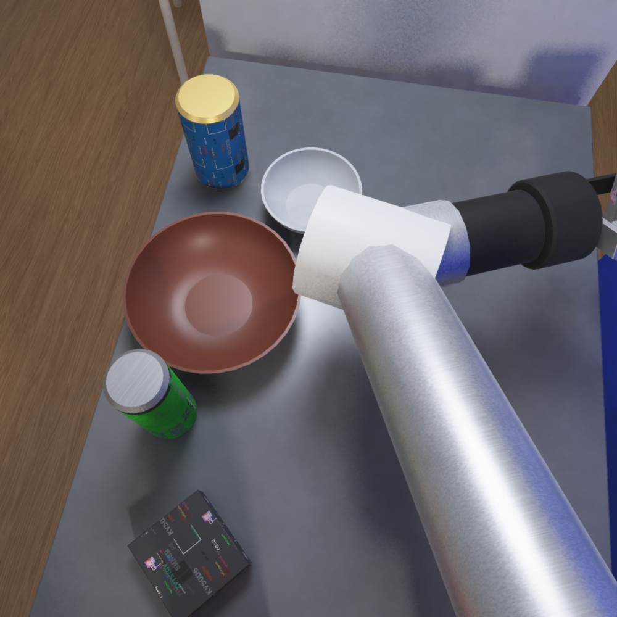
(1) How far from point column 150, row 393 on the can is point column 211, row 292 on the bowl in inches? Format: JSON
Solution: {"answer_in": 7.7}
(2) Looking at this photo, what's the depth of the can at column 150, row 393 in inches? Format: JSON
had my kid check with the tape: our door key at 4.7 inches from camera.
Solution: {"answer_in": 16.9}
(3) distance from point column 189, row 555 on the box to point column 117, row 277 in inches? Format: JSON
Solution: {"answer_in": 46.9}
